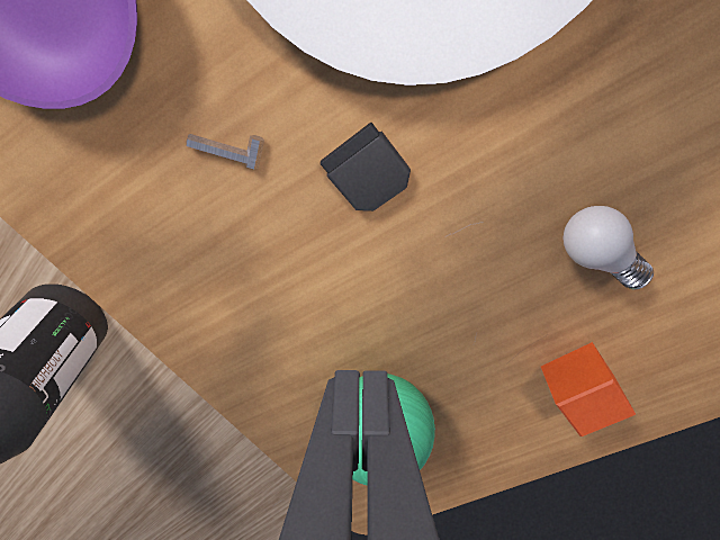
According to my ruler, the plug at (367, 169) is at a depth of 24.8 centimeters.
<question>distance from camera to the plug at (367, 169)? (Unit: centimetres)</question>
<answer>24.8 centimeters.</answer>
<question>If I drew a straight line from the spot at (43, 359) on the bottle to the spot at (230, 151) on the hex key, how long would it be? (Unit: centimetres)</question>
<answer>14.3 centimeters.</answer>
